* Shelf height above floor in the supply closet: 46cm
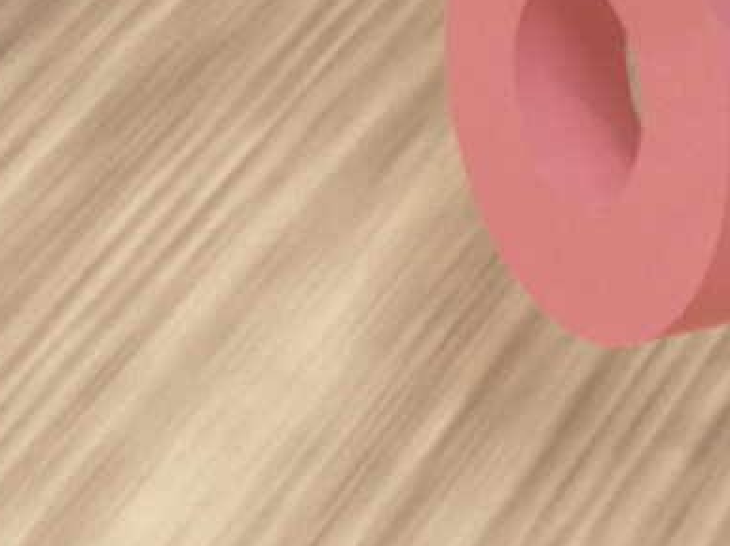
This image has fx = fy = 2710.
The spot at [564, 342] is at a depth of 49cm.
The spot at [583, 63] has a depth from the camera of 38cm.
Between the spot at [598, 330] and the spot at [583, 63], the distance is 4cm.
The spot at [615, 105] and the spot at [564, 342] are 11cm apart.
